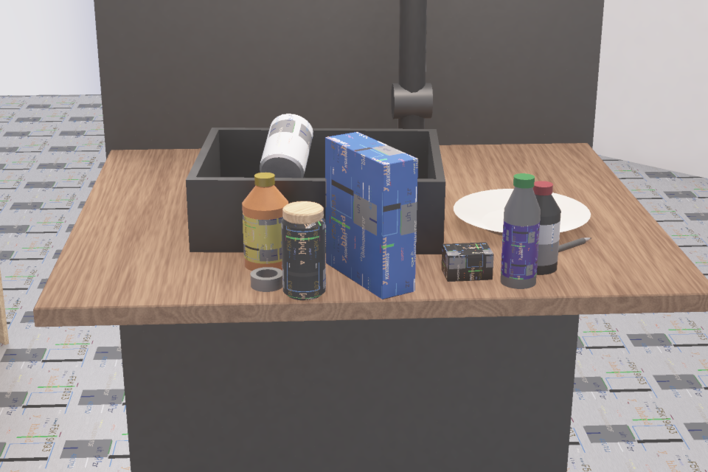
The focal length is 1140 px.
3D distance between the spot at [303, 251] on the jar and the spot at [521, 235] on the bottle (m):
0.31
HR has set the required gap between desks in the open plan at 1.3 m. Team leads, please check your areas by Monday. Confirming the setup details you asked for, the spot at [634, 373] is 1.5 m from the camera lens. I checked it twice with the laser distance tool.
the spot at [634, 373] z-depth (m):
1.5
